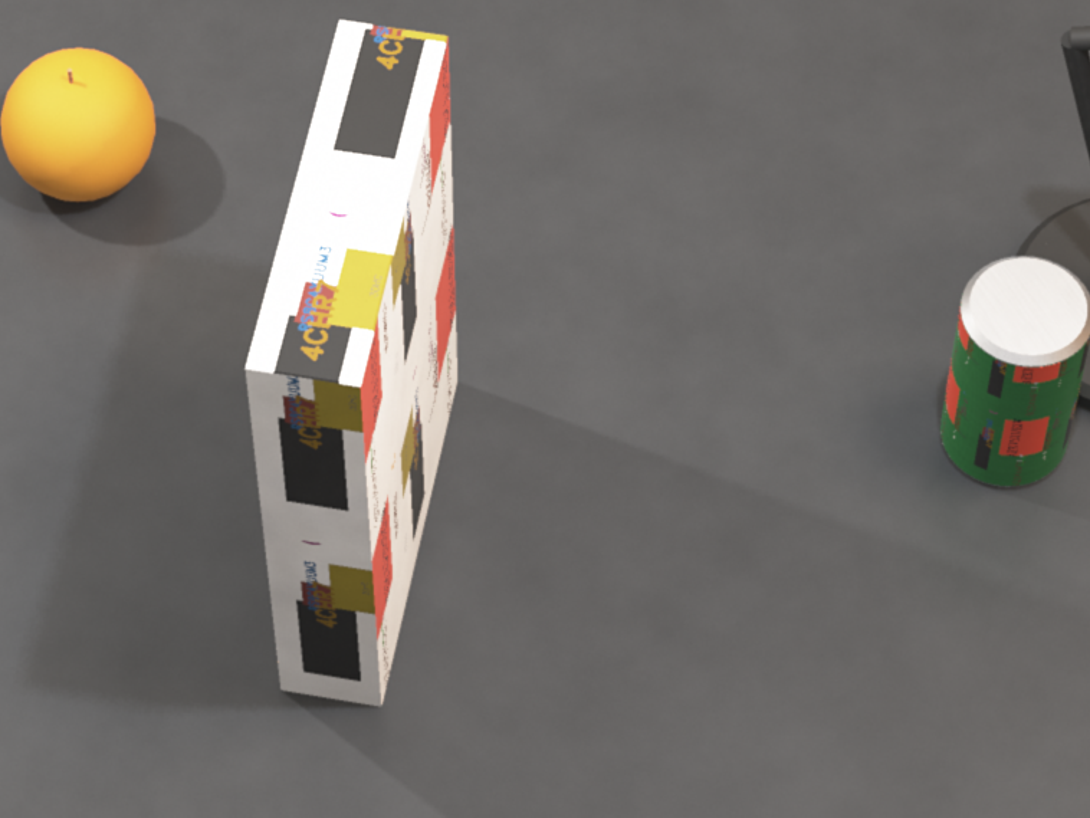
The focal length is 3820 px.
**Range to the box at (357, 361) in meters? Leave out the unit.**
1.67

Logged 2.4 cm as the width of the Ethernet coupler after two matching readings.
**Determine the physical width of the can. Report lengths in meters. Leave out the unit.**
0.06

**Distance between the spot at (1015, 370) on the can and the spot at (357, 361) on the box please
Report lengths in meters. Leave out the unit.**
0.38

